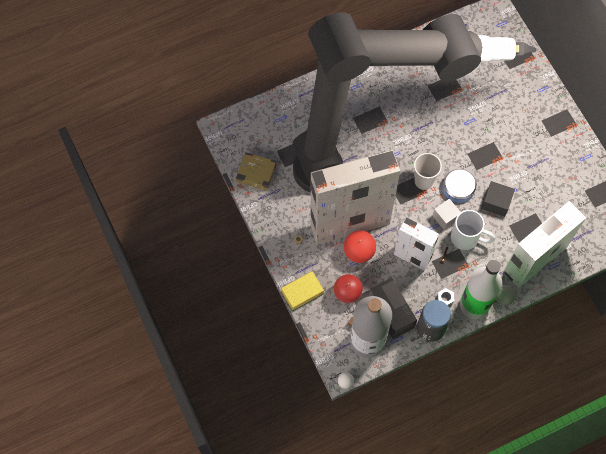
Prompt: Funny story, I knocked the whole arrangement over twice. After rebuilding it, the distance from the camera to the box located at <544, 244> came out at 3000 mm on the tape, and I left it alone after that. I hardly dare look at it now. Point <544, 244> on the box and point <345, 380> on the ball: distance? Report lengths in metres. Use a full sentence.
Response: The 3D distance between point <544, 244> on the box and point <345, 380> on the ball comes to 0.67 m.

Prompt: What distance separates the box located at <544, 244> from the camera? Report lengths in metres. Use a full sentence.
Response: Seen from the camera, the box located at <544, 244> lies at a depth of 3 m.

